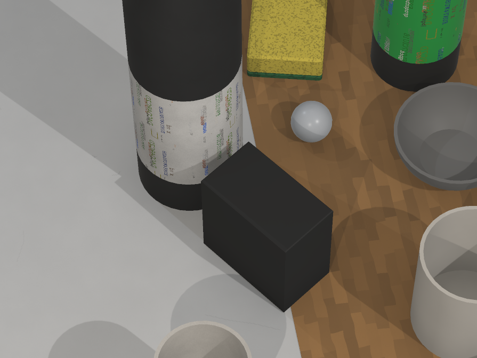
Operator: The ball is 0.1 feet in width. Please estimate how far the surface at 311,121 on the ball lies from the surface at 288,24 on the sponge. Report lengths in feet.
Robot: 0.3 feet
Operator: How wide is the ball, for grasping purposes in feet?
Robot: That's given as 0.1 feet.
